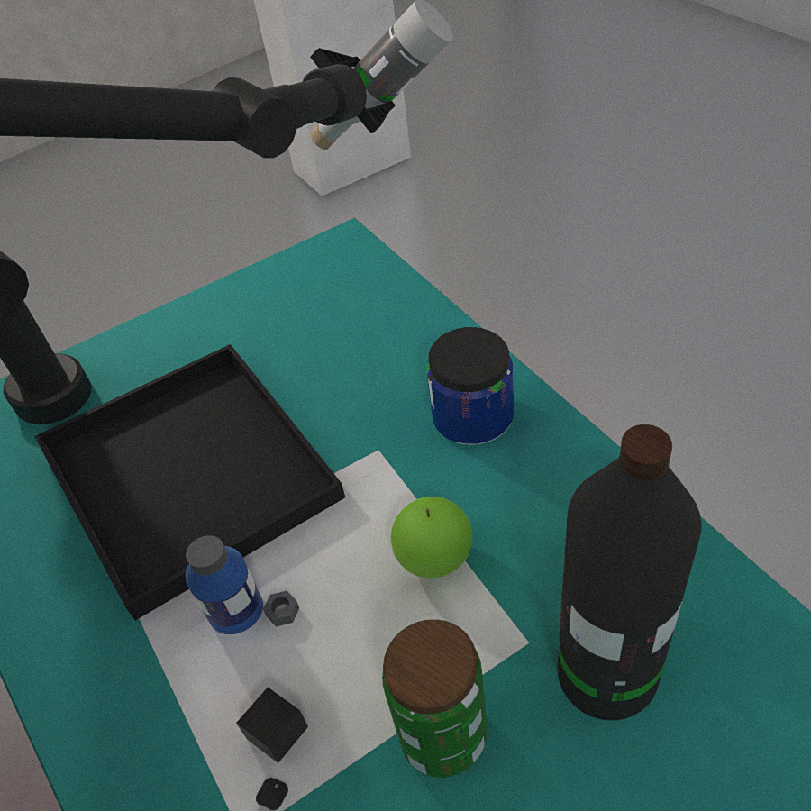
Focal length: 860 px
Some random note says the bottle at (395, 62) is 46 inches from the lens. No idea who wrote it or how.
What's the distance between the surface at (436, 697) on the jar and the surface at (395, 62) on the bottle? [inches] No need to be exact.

roughly 30 inches

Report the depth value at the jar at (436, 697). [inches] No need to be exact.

Looks like 23 inches.

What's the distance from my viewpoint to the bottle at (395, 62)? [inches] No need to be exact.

41 inches, roughly.

